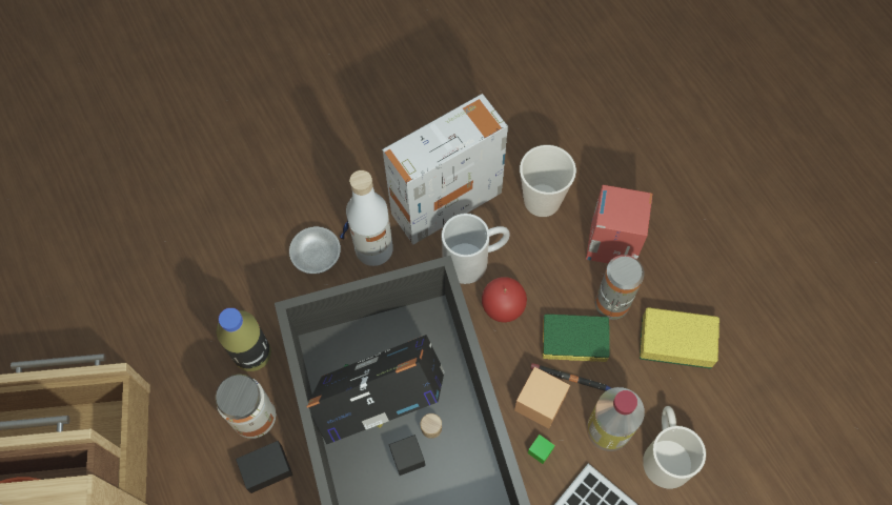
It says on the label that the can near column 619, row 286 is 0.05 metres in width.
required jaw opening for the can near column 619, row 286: 0.05 metres
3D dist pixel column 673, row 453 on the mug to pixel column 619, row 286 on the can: 0.27 metres
